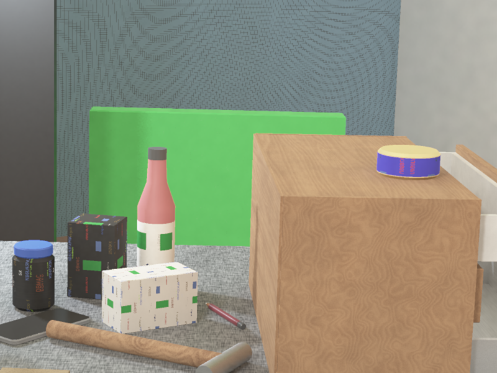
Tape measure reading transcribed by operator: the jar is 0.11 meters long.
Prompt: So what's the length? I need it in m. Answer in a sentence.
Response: The stated value is 0.11 meters.

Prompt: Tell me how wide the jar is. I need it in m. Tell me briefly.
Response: 0.06 meters wide.

